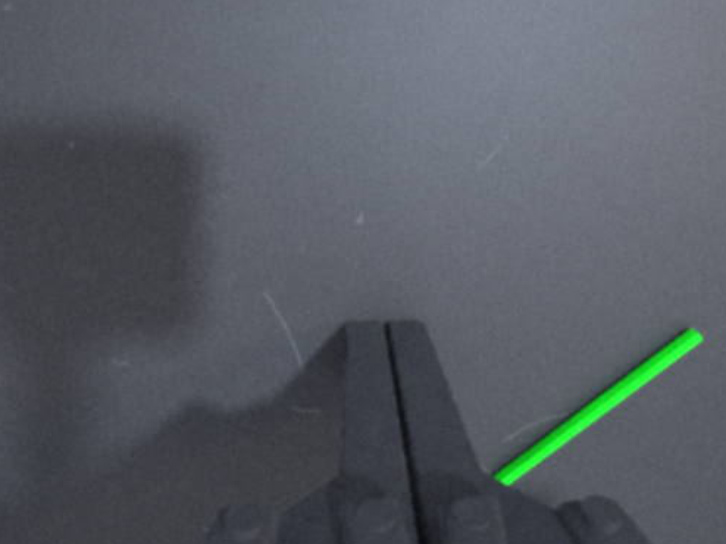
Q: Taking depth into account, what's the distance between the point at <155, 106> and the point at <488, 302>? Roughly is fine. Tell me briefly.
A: The distance is about 3 inches.
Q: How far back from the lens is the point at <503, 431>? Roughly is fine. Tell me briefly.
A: About 5 inches.
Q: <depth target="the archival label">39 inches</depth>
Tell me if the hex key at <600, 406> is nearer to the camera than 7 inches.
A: Yes
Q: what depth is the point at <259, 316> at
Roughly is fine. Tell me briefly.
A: I'd estimate 5 inches.
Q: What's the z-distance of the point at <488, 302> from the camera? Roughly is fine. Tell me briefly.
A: The point at <488, 302> sits about 5 inches away.
